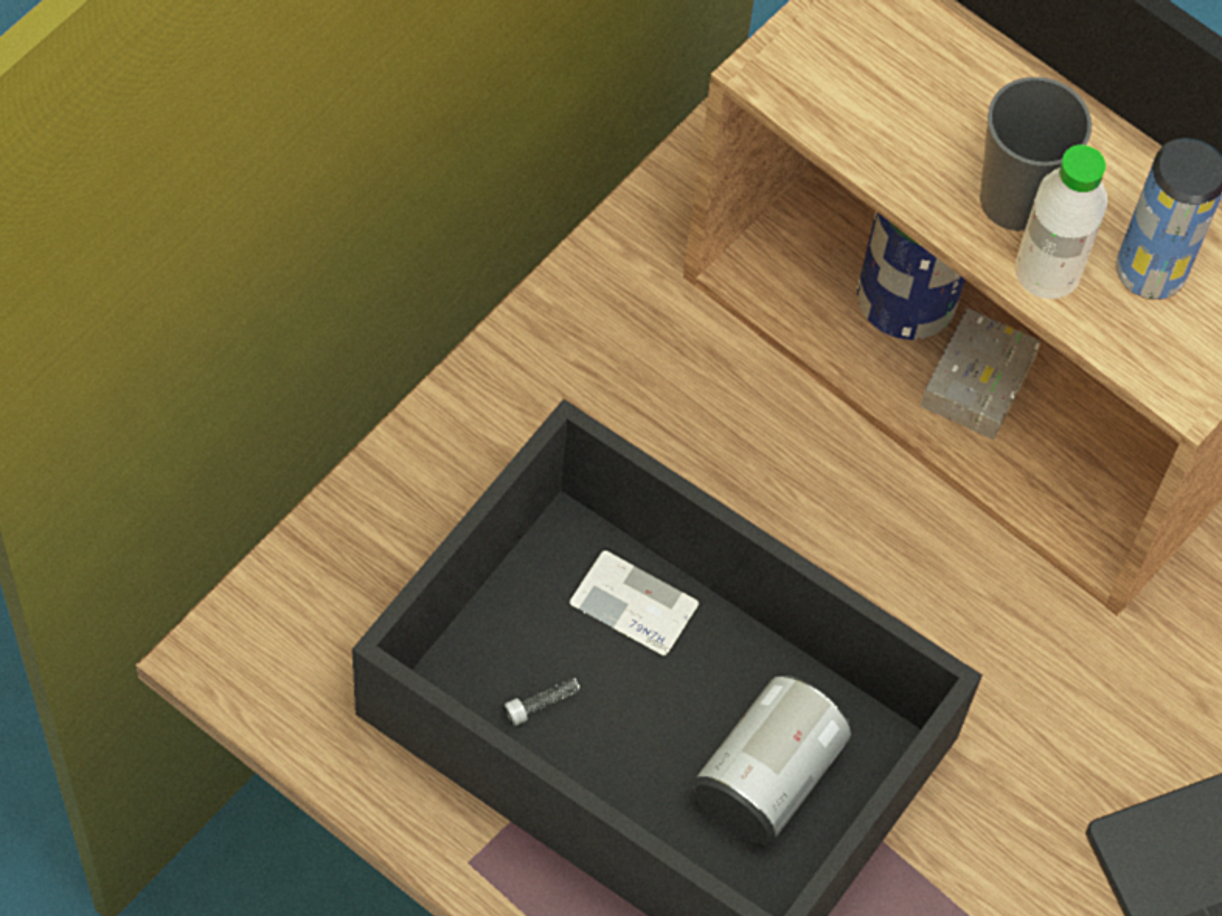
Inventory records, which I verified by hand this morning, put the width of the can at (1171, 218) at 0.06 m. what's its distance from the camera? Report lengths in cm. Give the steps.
Real size ≈ 6.0 cm (given)
Edges: (1136, 205), (1206, 233)
Size in the image = √((1206 - 1136)² + (233 - 205)²) = 75 px
Focal length ≈ 3110 px
Distance = focal length · real size / size in the image = 3110 · 6.0 / 75 = 248.8 cm
